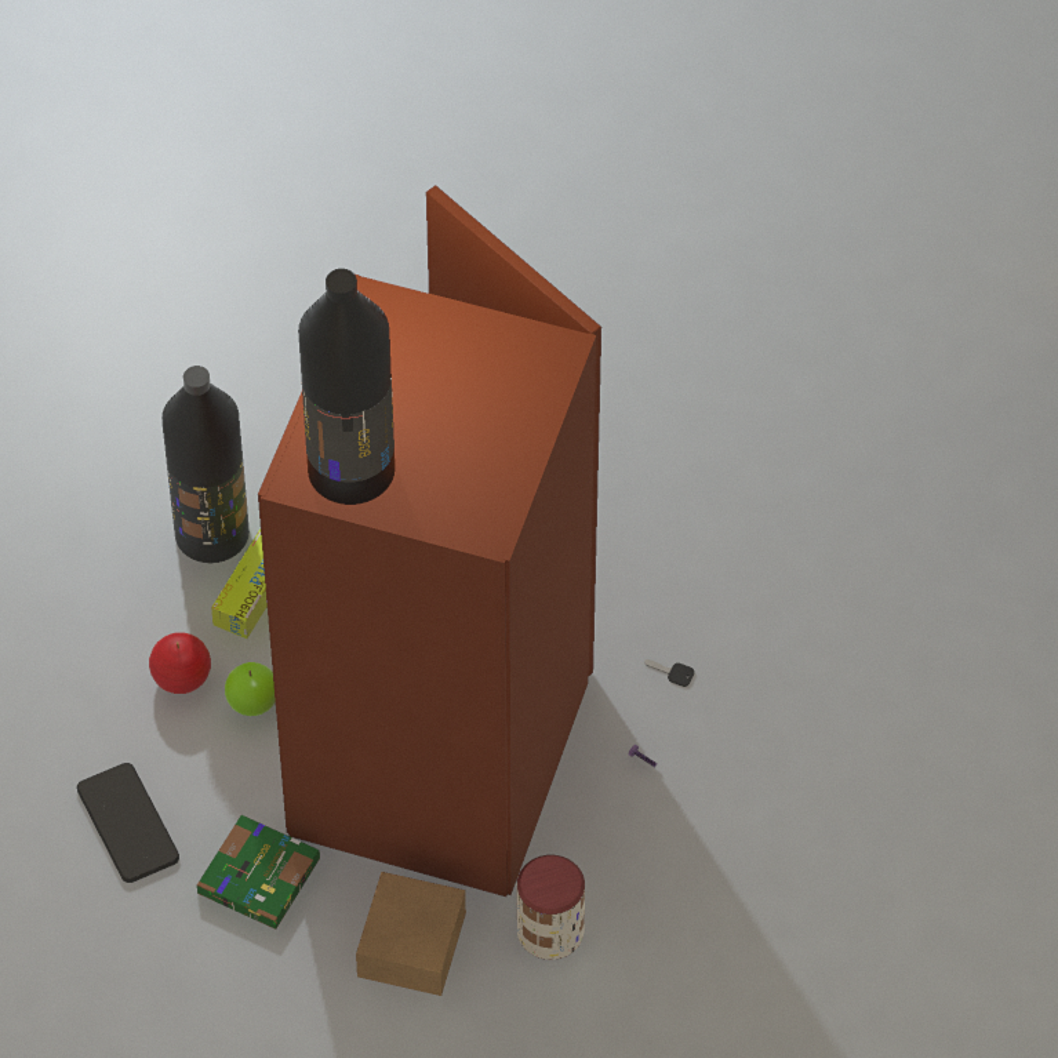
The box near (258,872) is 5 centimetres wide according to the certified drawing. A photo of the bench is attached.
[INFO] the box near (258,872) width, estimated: 5 centimetres
